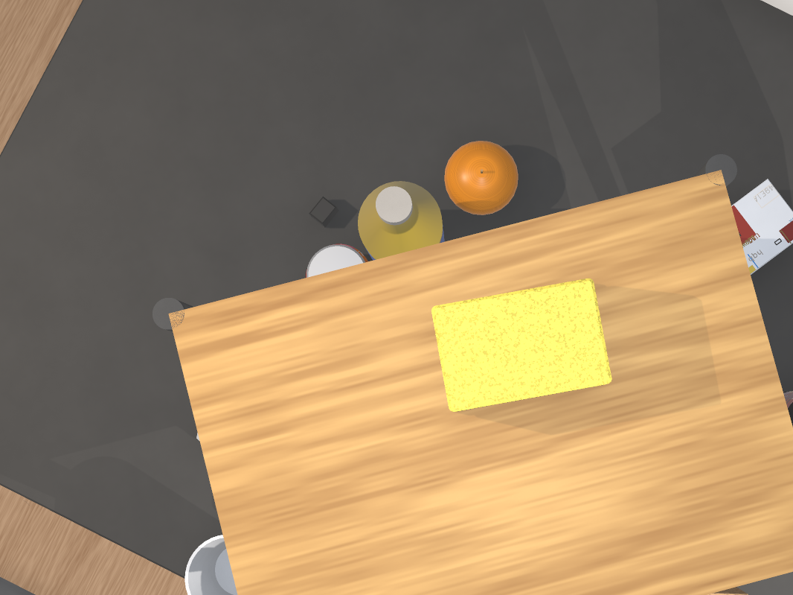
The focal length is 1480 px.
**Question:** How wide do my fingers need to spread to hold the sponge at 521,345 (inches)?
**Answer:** 2.7

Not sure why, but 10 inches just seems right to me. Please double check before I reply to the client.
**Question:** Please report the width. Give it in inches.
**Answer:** 2.7

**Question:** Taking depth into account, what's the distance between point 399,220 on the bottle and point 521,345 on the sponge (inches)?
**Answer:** 11.5

